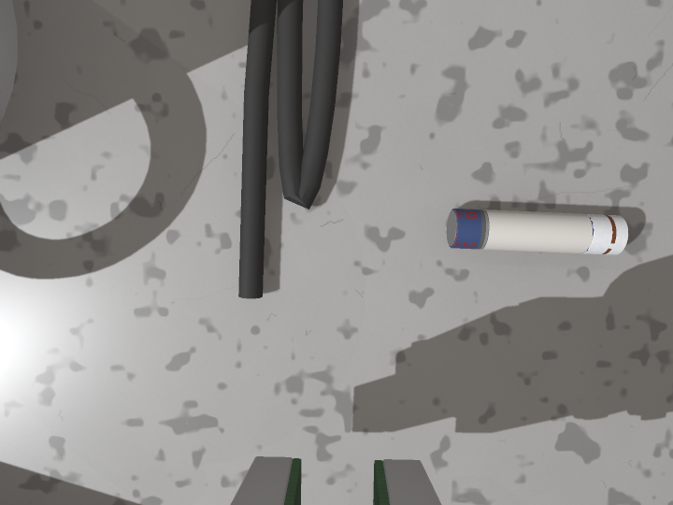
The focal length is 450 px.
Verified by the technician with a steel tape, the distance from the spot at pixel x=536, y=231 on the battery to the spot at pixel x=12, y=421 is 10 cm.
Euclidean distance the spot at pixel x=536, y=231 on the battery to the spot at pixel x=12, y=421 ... 10 cm
